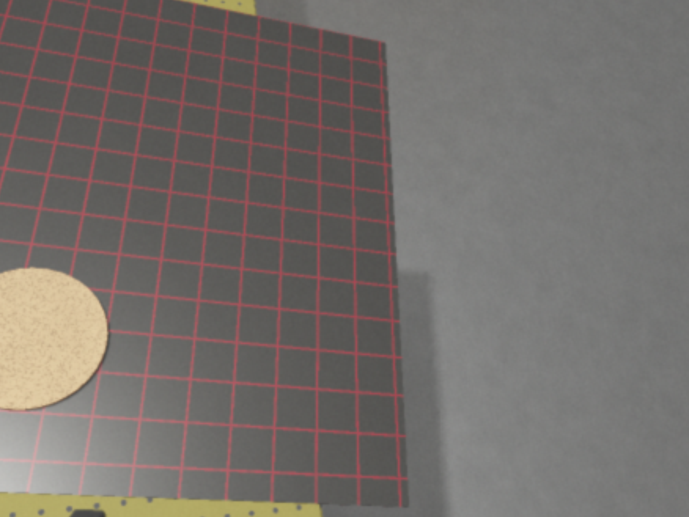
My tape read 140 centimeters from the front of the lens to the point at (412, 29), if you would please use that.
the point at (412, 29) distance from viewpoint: 140 centimeters.
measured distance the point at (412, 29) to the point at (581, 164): 44.8 centimeters.
